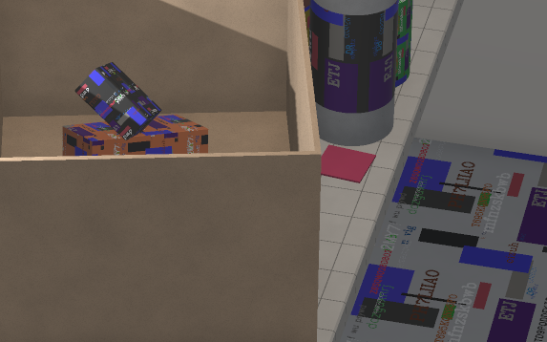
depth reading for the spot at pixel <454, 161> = 4.45 meters
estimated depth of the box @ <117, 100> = 2.58 meters
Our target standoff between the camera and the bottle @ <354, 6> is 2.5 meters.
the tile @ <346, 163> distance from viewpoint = 2.79 meters
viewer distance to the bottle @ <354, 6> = 2.72 meters
